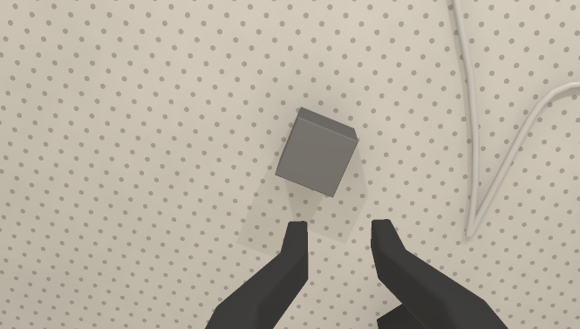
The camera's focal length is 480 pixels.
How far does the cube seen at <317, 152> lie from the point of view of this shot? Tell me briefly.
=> Close to 251 mm.
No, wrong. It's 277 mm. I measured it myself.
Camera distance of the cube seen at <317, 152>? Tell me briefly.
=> The depth is 277 mm.
